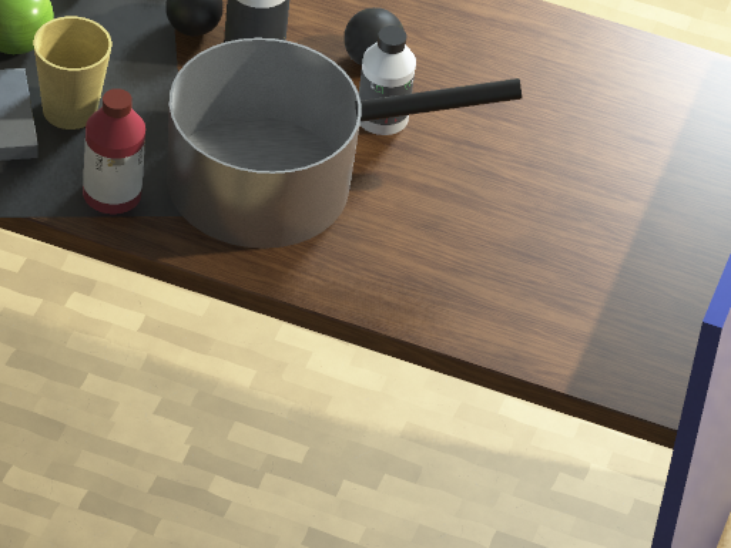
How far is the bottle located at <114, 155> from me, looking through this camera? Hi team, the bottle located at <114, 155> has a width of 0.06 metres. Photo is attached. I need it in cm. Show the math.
Actual size = 6.0 cm, as given
Endpoints: (84, 149), (142, 152)
Size in pixels = √((142 - 84)² + (152 - 149)²) = 58 px
Focal length ≈ 3710 px
Distance from the camera = focal length × actual size / size in pixels = 3710 × 6.0 / 58 = 383.8 cm
